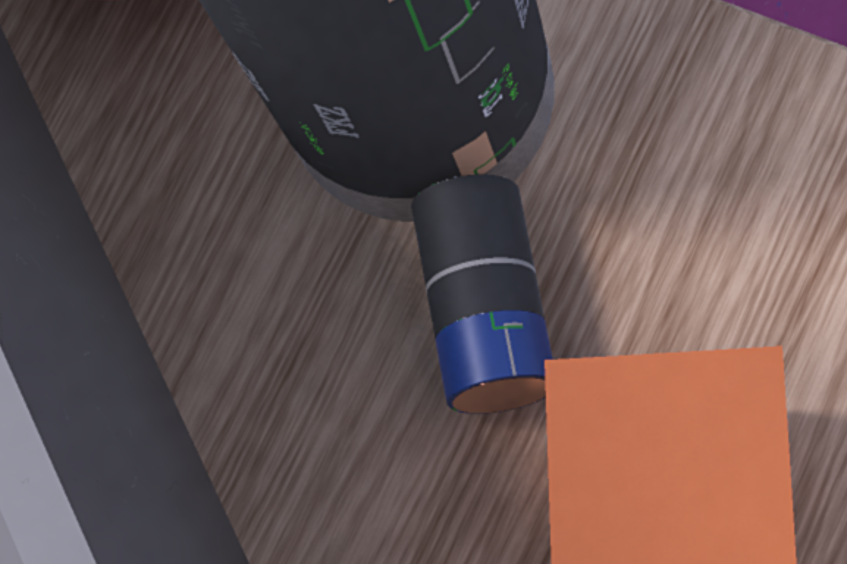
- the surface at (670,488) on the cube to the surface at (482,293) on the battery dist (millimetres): 72
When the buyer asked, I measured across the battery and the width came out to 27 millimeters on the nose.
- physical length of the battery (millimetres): 59
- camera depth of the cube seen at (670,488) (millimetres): 375
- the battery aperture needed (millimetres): 27
